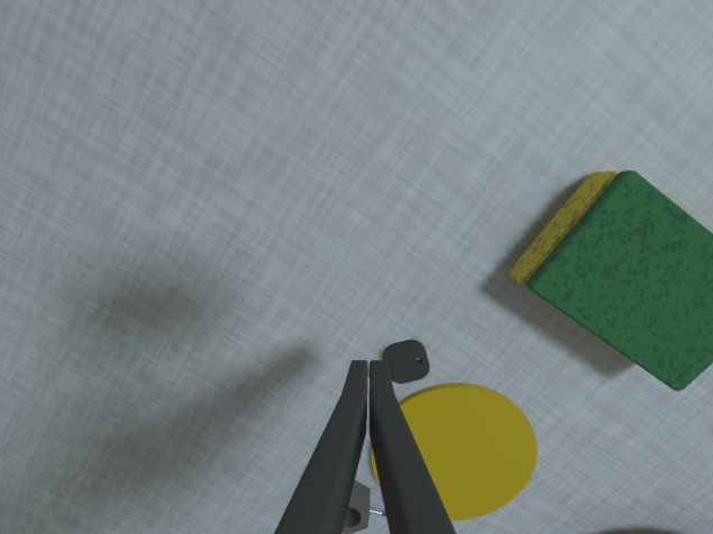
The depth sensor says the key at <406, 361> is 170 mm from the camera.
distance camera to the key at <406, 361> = 170 mm
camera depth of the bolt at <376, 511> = 200 mm
